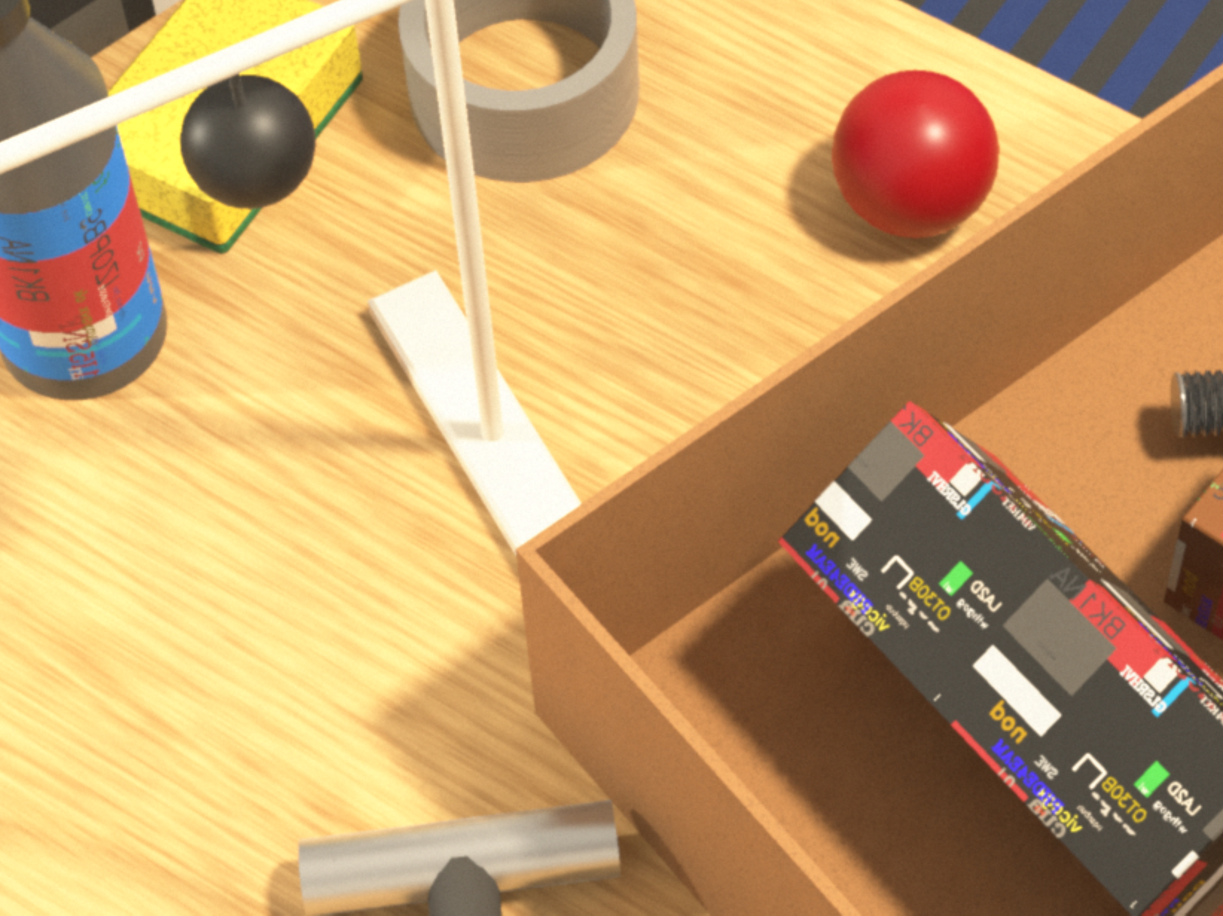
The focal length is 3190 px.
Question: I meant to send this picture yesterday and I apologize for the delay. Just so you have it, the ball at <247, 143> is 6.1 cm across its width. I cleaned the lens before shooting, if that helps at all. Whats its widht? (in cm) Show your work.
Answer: Physical size = 6.1 cm (given)
So the width is 6.1 cm.
